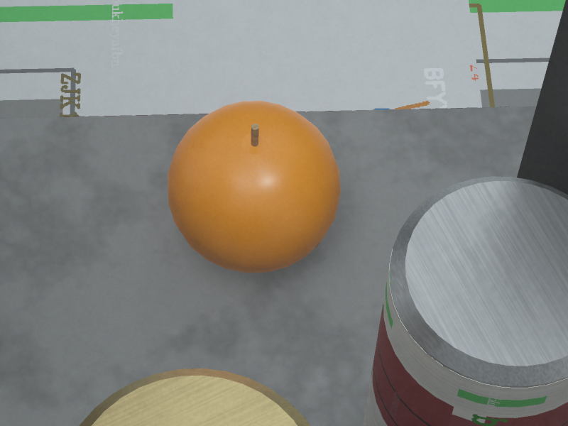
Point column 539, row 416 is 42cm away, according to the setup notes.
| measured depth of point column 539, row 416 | 42cm |
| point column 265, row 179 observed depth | 49.9cm |
